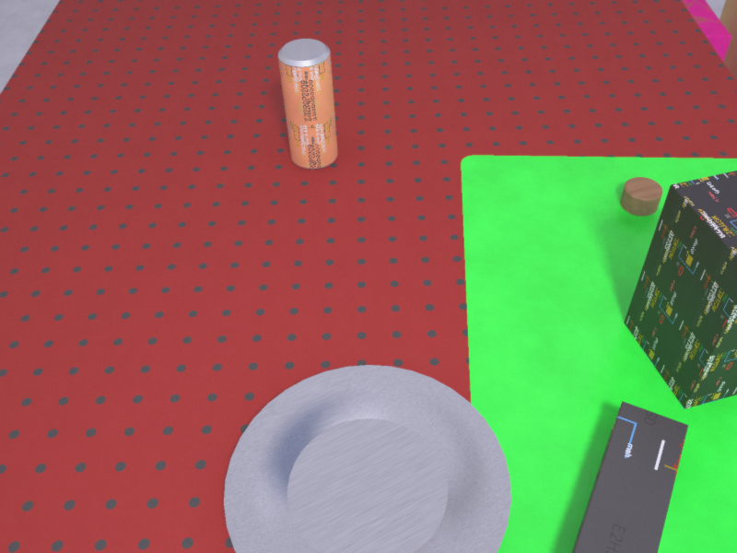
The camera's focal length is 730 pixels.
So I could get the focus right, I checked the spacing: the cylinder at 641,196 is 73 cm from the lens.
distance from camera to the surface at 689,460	55 cm
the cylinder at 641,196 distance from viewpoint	73 cm
